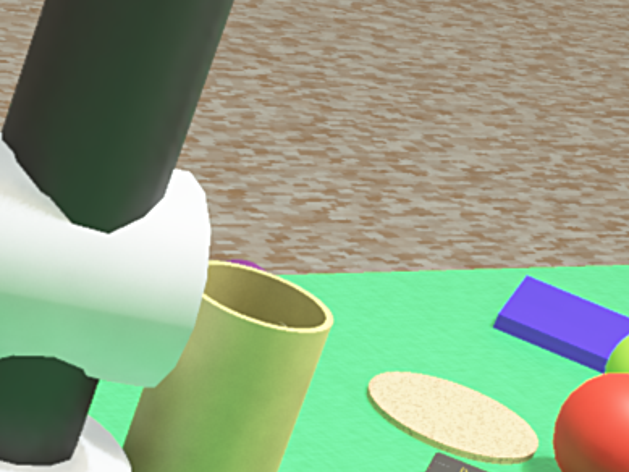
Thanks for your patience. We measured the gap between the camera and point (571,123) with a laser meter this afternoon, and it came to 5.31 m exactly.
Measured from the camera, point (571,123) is 5.31 m away.
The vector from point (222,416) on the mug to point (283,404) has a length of 0.03 m.
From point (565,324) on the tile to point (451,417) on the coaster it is 0.21 m.
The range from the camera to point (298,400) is 1.36 m.
